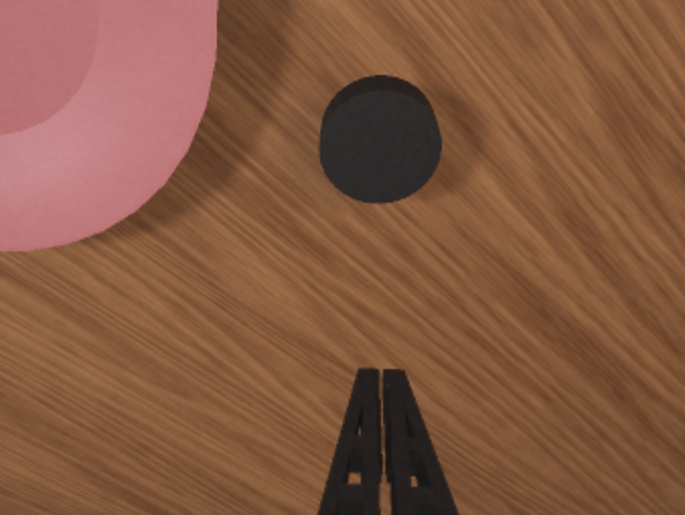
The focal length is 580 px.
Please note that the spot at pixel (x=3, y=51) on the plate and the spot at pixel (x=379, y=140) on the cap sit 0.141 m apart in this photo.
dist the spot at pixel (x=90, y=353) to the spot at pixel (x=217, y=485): 0.127 m
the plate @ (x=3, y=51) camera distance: 0.208 m
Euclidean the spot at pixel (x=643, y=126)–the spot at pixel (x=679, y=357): 0.133 m
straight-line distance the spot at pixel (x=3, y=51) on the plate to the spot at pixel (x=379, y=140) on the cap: 0.141 m
